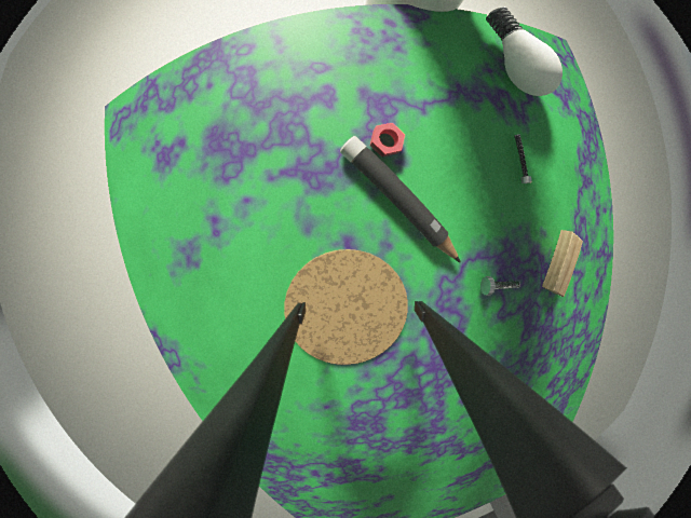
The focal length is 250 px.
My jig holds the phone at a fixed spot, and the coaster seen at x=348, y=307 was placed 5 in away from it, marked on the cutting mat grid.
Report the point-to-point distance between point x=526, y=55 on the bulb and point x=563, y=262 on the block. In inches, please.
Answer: Straight line: 5 in.
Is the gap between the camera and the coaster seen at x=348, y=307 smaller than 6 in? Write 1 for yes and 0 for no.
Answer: 1
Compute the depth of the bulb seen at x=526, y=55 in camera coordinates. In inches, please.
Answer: It's 3 in away.
